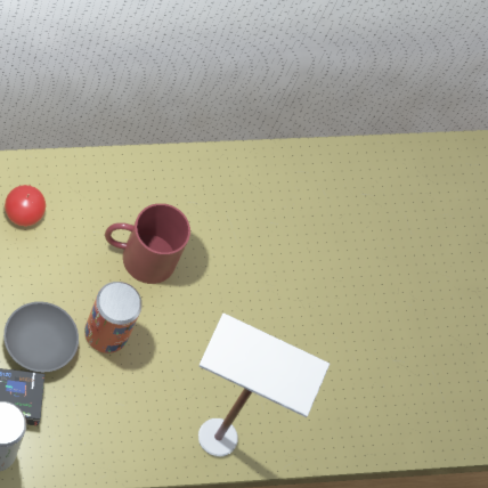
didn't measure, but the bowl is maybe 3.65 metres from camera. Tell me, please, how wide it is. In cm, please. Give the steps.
Depth ≈ 293.5 cm
Edge pixels: (15, 310), (66, 362)
Apparent span = √((66 − 15)² + (362 − 310)²) = 73 px
Focal length ≈ 2020 px
Real span = depth × apparent span ÷ focal length = 293.5 × 73 ÷ 2020 = 10.6 cm
